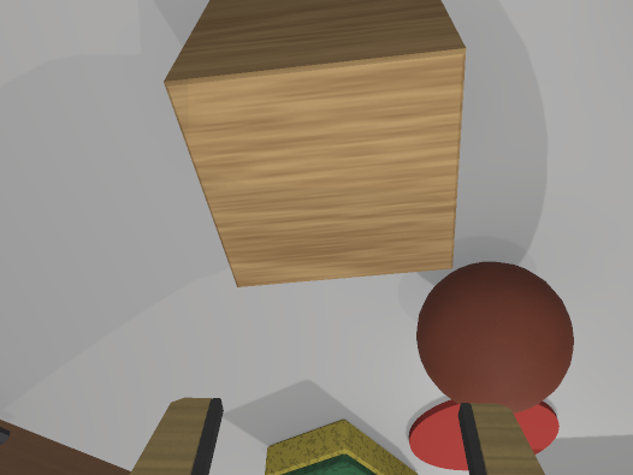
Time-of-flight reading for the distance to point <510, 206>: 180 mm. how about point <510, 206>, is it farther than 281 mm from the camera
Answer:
No
